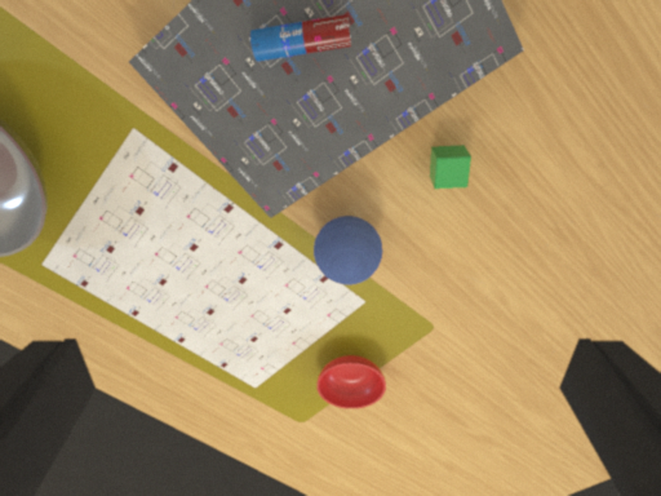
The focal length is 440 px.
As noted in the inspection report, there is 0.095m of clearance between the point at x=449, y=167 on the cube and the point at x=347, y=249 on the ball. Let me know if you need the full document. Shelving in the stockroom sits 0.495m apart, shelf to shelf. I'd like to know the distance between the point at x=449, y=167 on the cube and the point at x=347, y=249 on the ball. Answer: 0.095m
